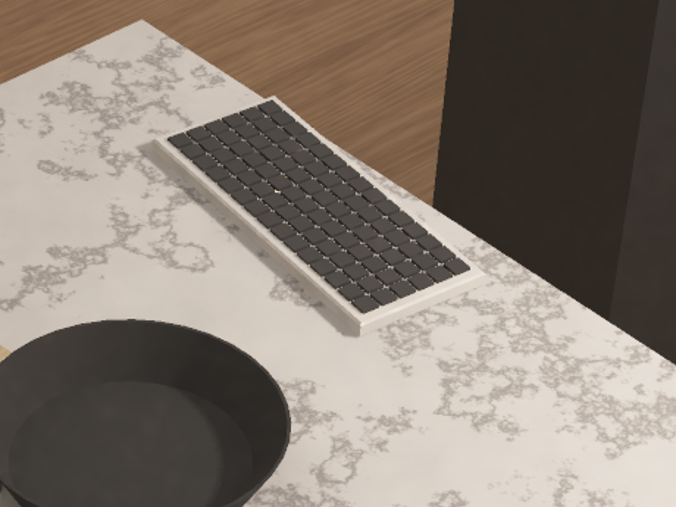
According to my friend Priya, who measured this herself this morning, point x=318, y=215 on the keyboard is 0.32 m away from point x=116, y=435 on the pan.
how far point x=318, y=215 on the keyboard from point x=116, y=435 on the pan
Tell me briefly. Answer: Straight line: 0.32 m.
